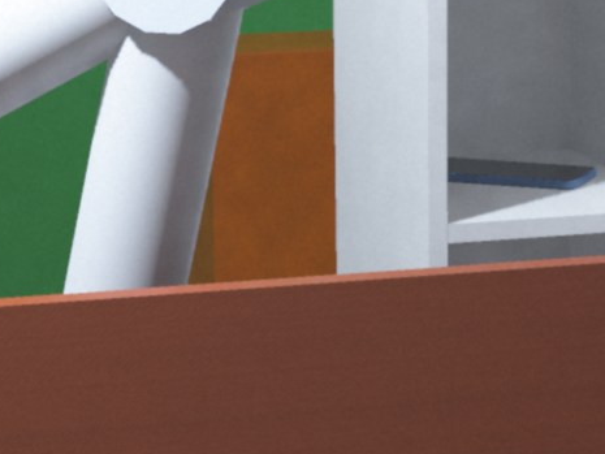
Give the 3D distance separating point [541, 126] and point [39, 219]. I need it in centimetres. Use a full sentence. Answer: Point [541, 126] and point [39, 219] are 287 centimetres apart.
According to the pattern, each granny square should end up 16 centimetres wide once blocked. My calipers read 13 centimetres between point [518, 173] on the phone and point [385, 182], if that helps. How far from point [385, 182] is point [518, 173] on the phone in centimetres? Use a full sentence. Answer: Point [518, 173] on the phone and point [385, 182] are 13 centimetres apart.
